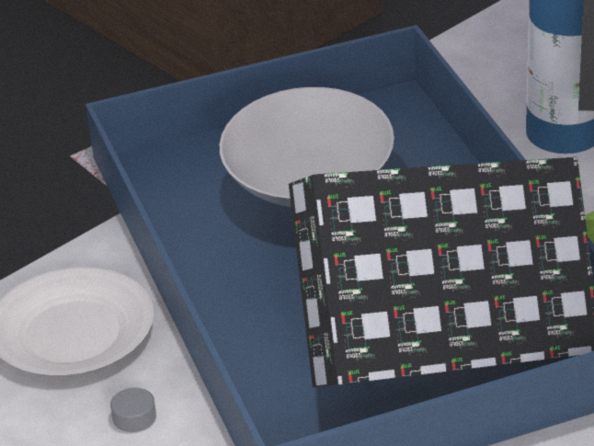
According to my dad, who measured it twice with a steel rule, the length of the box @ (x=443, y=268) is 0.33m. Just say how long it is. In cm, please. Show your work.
Real span ≈ 33.0 cm (your figure)
Answer: 33.0 cm
